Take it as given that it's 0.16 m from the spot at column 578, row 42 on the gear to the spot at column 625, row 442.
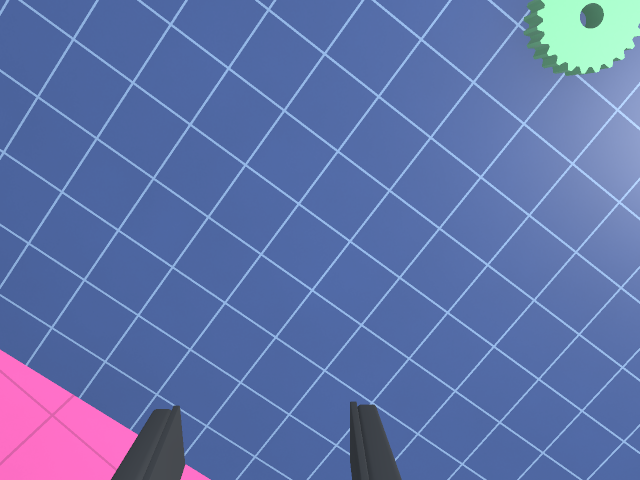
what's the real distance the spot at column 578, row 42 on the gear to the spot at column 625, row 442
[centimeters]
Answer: 16 cm
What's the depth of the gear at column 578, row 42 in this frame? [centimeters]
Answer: about 17.6 cm
